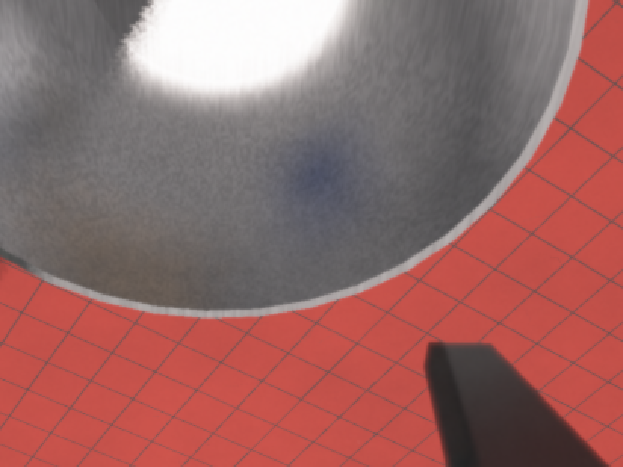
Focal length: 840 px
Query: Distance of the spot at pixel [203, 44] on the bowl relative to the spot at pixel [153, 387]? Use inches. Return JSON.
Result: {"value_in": 6.4}
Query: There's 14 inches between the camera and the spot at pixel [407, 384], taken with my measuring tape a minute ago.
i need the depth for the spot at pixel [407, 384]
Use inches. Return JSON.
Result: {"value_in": 14}
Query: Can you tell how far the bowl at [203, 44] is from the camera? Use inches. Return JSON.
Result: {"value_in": 10.1}
